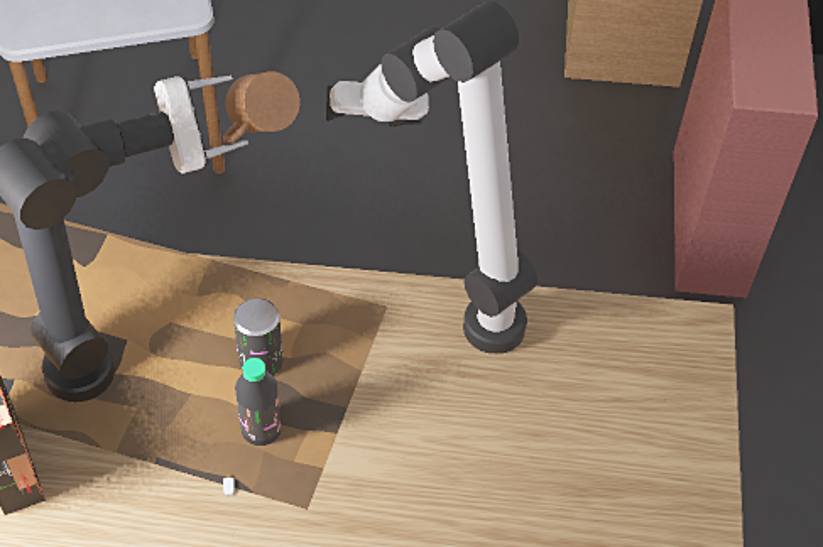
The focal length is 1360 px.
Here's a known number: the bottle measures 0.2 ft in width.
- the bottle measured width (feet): 0.2
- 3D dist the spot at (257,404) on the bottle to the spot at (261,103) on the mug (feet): 1.5
